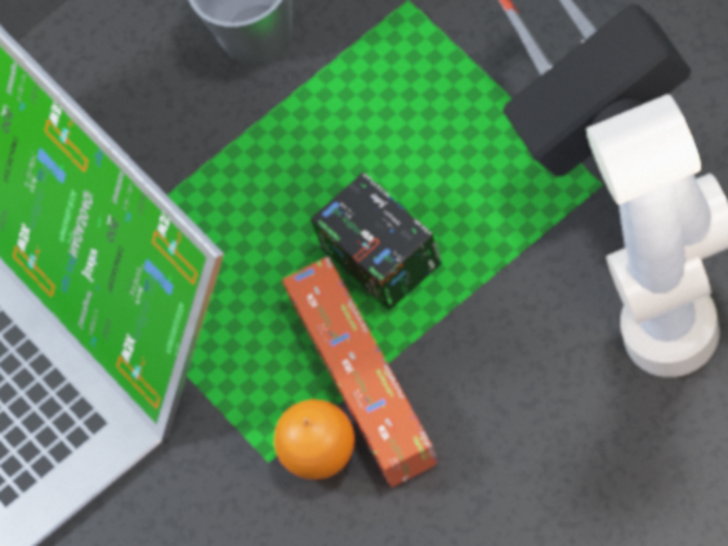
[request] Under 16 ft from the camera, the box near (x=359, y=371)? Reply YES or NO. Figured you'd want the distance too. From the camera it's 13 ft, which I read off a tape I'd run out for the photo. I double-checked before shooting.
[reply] YES
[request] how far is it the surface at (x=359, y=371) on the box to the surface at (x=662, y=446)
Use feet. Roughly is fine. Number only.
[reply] 1
